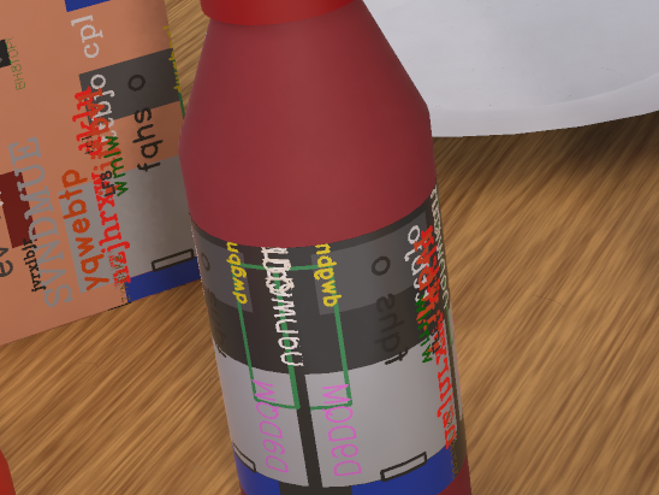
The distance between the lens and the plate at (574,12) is 59.9 cm.
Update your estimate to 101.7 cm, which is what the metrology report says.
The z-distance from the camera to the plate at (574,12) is 101.7 cm.
